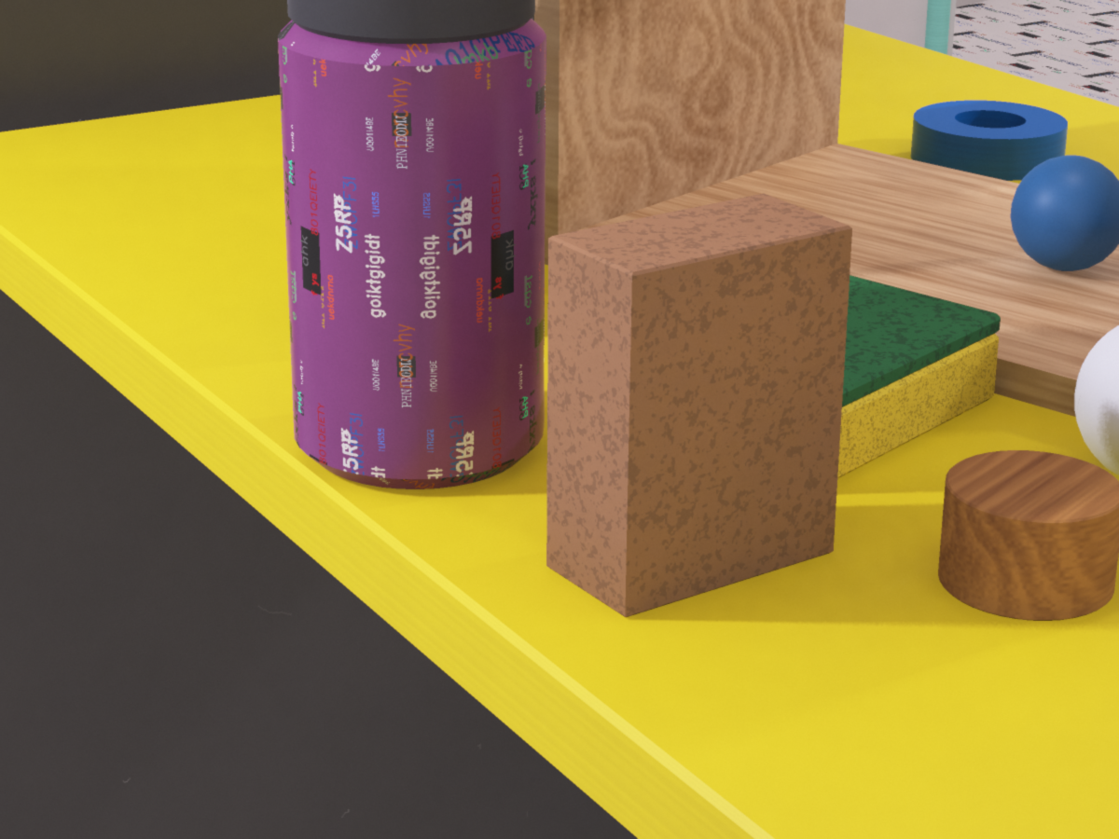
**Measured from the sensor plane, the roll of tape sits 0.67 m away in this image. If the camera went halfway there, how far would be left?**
That comes to 0.335 m.

